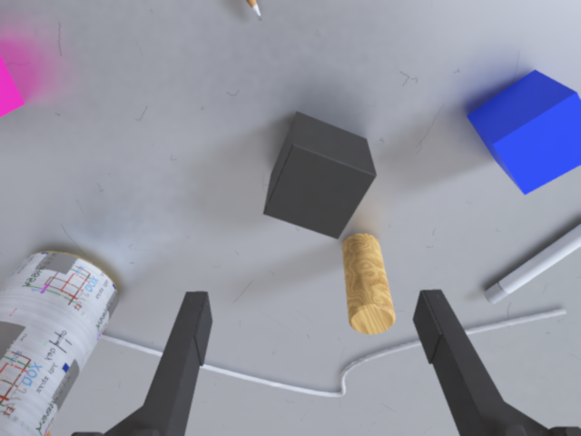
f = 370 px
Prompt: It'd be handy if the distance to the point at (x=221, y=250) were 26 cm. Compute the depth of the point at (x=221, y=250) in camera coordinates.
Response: Approximately 23.2 cm.

